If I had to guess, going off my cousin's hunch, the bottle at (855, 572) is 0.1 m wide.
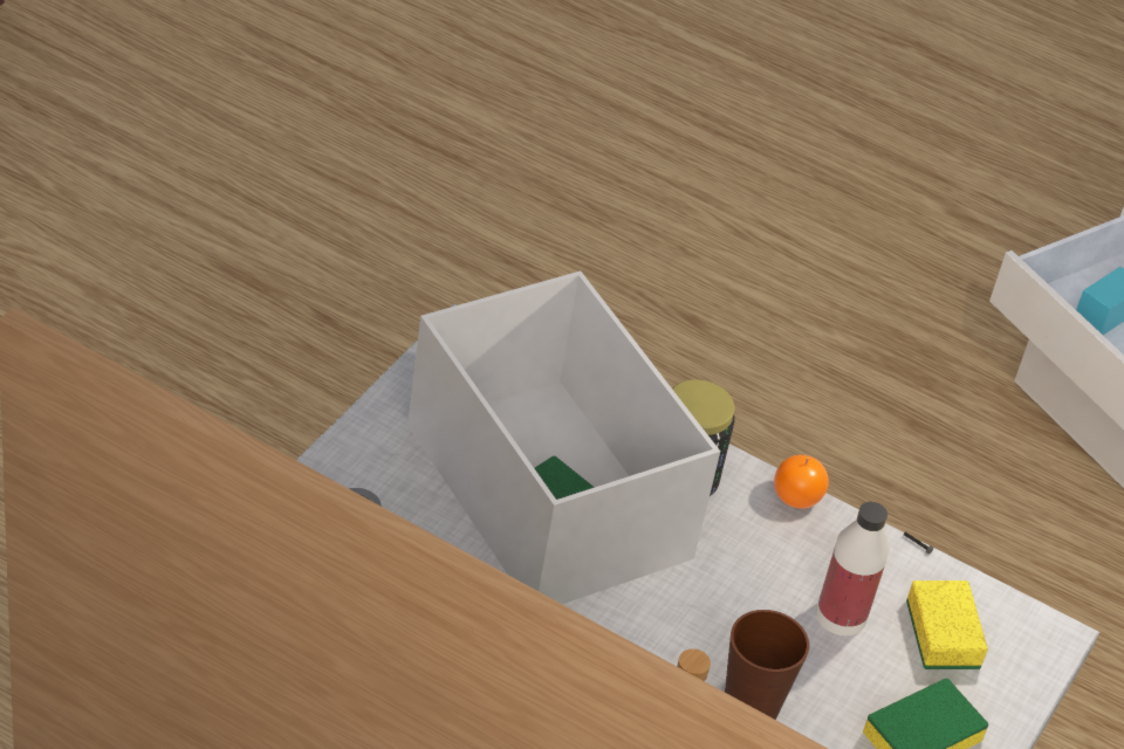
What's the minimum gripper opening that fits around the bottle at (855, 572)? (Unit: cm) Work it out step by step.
Depth ≈ 267.9 cm
Endpoints: (830, 560), (880, 576)
Apparent span = √((880 − 830)² + (576 − 560)²) = 52 px
Focal length ≈ 2560 px
Actual span = depth × apparent span / focal length = 267.9 × 52 / 2560 = 5.4 cm
